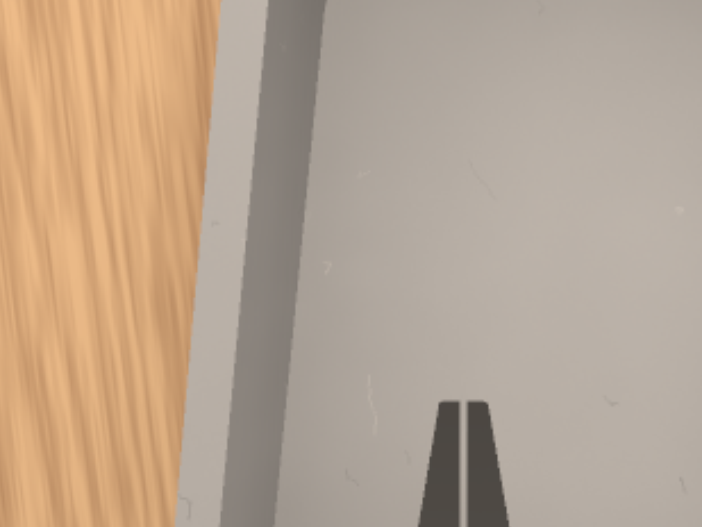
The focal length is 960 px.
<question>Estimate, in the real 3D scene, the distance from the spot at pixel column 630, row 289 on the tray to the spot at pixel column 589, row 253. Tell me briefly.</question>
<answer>It comes to 0.9 centimeters.</answer>
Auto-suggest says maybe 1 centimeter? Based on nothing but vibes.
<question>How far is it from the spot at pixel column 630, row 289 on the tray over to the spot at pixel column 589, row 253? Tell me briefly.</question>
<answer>Looks like 0.9 centimeters.</answer>
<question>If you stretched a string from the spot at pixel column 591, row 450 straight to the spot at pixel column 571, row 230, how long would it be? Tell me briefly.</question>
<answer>Just about 3.6 centimeters.</answer>
